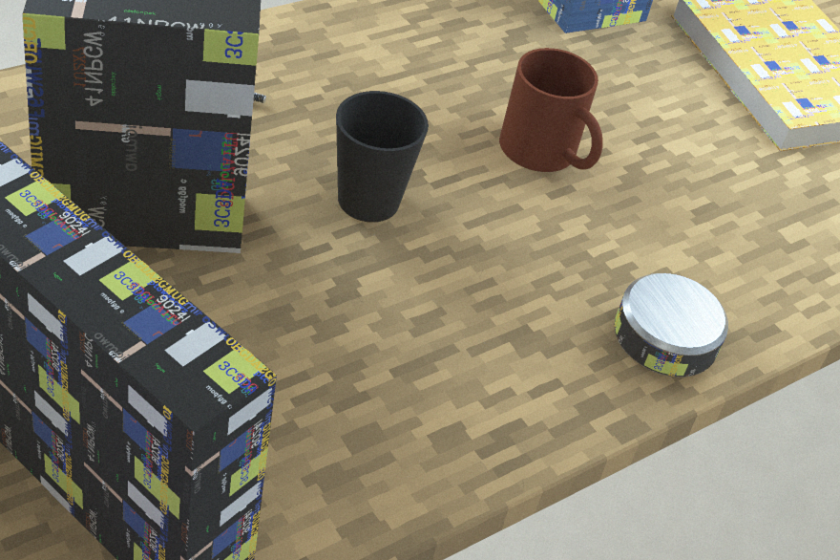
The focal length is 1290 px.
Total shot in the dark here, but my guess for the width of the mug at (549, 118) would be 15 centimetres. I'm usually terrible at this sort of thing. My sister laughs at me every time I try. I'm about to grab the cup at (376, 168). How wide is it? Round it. Probably around 6 centimetres.
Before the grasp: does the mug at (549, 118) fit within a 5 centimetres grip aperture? No.
